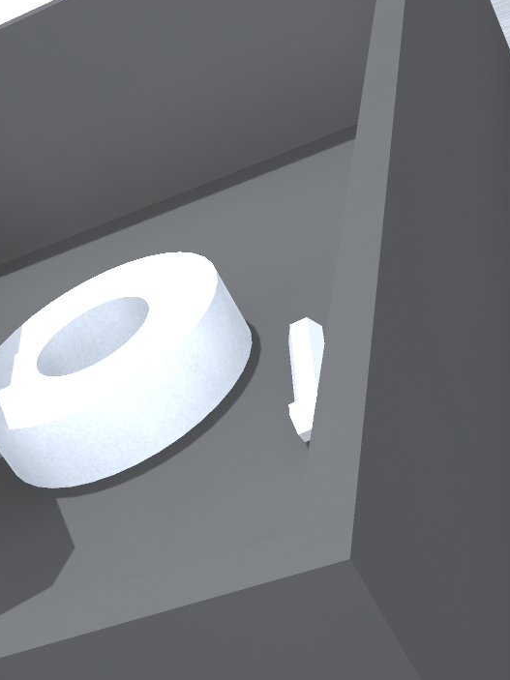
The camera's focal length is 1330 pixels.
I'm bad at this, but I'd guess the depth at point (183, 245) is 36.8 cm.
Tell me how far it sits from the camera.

About 40.5 cm

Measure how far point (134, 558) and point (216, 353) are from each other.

About 5.8 cm

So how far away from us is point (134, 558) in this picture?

About 28 cm

